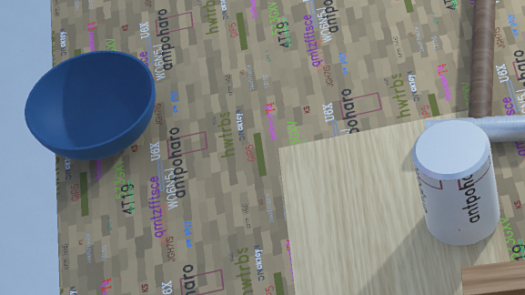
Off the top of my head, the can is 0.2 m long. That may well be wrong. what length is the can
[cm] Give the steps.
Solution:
Distance from the camera ≈ 142.8 cm
Endpoints: (446, 121), (466, 245)
Size in pixels = sqrt((466 - 446)^2 + (245 - 121)^2) = 126 px
Focal length ≈ 1490 px
True size = distance from the camera * size in pixels / focal length = 142.8 * 126 / 1490 = 12.1 cm
